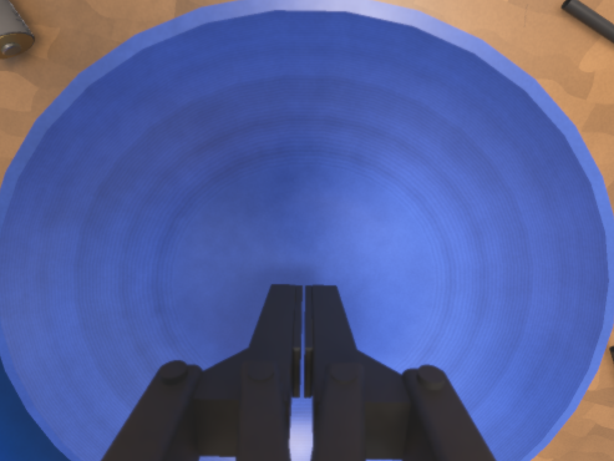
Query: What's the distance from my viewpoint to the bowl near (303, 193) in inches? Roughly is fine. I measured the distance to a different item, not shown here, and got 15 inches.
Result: 5 inches.
